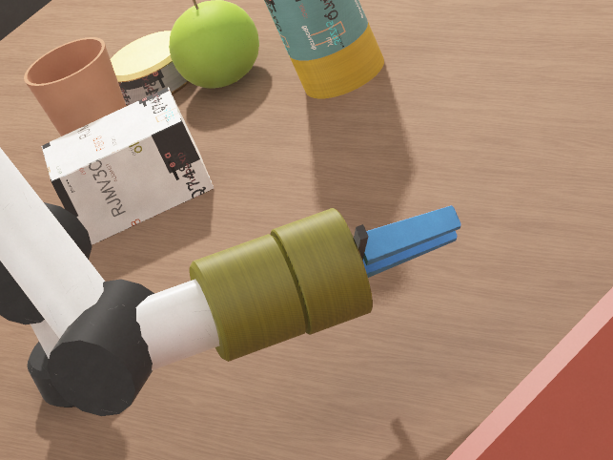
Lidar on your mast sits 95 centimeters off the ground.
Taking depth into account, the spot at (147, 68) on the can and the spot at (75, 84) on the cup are 14 centimeters apart.
